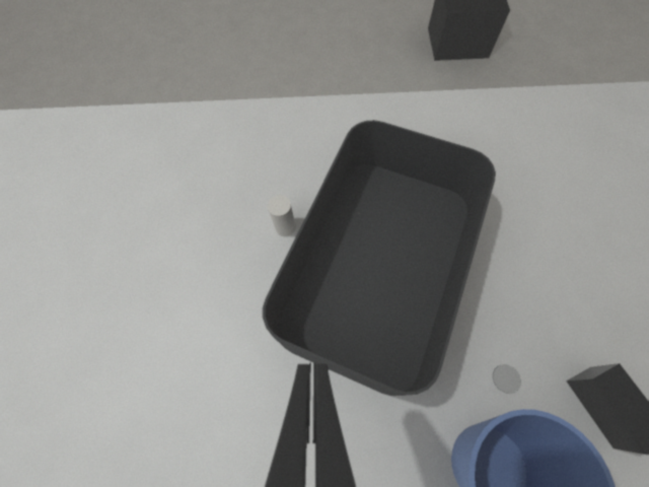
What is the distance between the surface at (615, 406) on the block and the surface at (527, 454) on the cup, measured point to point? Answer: 6.8 cm
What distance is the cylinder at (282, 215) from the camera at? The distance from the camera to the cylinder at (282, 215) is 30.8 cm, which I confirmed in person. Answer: 30.8 cm
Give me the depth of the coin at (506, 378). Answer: 28.9 cm
